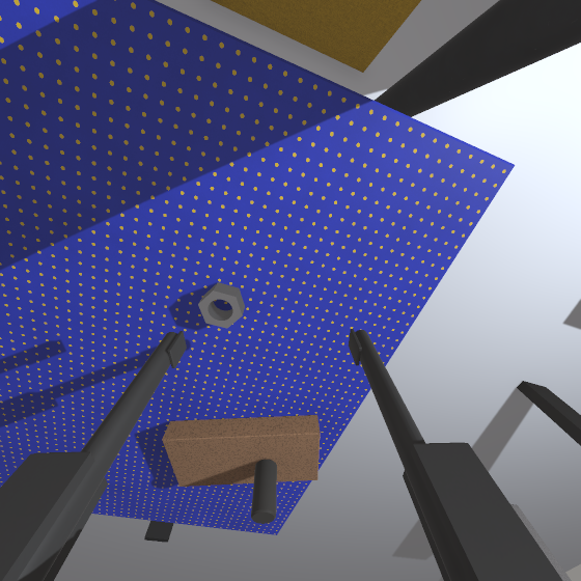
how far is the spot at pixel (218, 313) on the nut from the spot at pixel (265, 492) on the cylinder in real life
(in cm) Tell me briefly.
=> Just about 19.3cm.
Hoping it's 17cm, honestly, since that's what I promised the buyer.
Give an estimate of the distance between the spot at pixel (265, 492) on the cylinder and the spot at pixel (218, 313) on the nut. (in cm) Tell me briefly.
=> Somewhere around 19.3cm.
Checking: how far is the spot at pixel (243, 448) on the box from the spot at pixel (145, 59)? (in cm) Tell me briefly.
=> Around 34cm, point to point.
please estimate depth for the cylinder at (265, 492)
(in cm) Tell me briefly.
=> Somewhere near 25.1cm.
